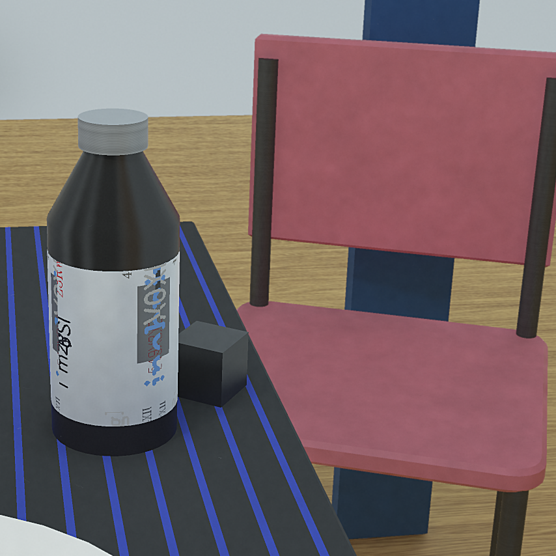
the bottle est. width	57 millimeters
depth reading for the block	599 millimeters
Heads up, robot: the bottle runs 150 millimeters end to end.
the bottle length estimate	150 millimeters
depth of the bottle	518 millimeters
